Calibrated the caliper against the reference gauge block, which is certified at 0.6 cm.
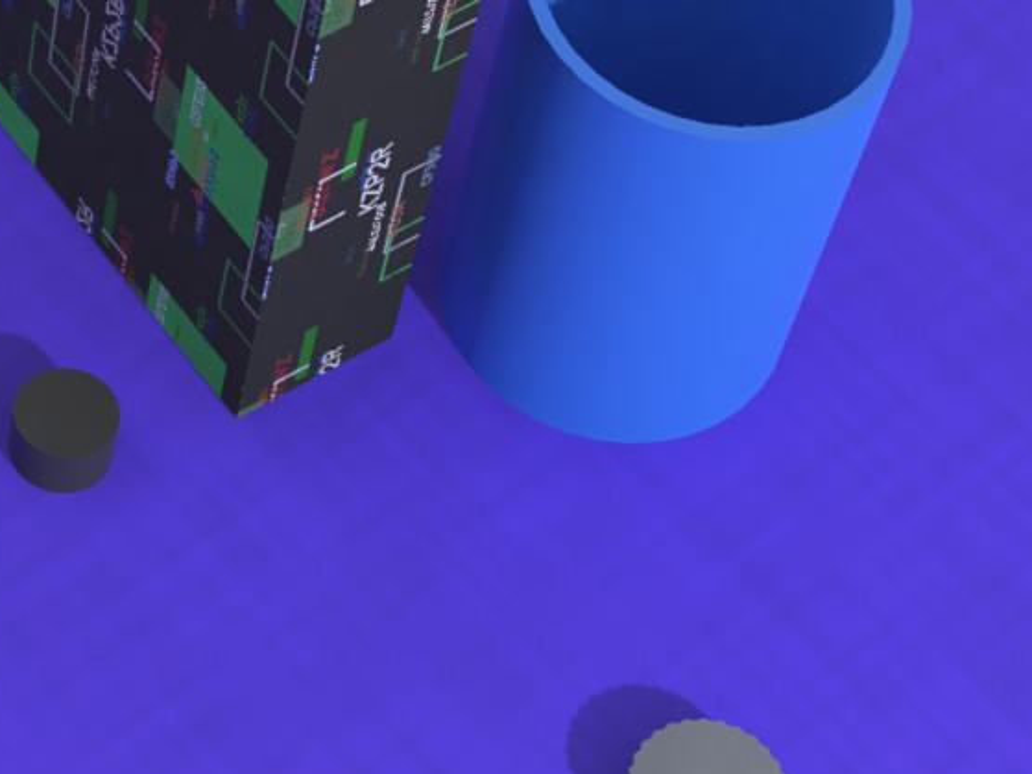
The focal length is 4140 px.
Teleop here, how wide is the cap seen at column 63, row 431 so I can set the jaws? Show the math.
Distance ≈ 76.1 cm
Endpoints: (12, 423), (115, 438)
Span in pixels = √((115 - 12)² + (438 - 423)²) = 104 px
Real span = distance · span in pixels / focal length = 76.1 · 104 / 4140 = 1.9 cm
